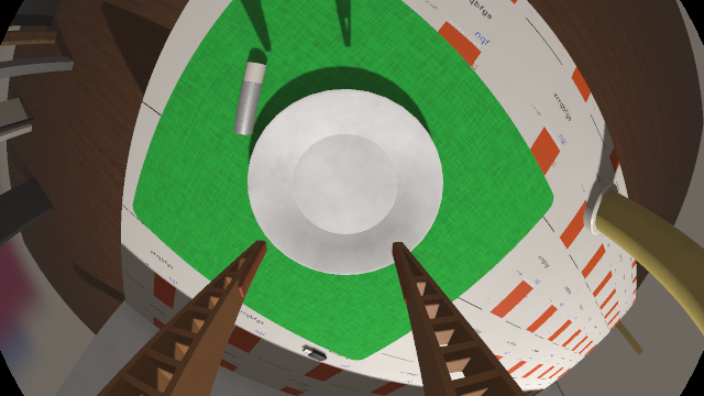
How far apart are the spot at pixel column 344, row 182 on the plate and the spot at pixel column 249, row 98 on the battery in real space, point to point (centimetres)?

11.6cm

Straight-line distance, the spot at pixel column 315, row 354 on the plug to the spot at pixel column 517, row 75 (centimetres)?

46.5cm

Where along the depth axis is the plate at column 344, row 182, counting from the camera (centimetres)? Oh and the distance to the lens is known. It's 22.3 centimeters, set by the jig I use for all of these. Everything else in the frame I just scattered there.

22.3cm

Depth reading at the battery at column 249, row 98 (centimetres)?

18cm

